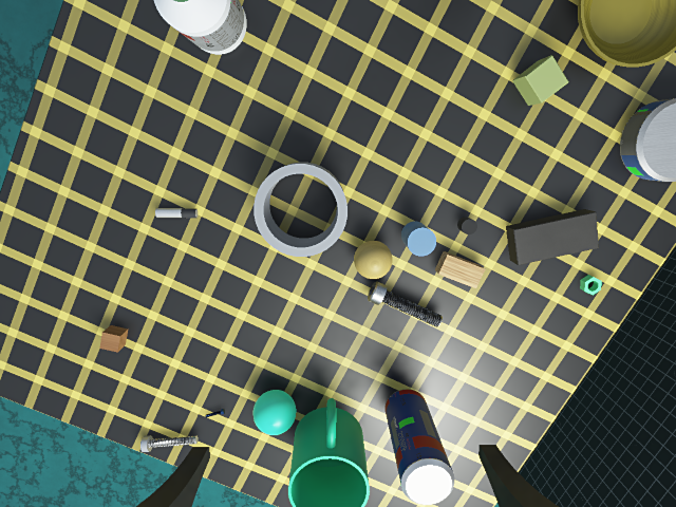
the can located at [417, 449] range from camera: 44 cm
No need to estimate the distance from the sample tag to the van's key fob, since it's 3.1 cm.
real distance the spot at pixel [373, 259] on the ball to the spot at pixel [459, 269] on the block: 10.6 cm
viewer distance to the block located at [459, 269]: 49.8 cm
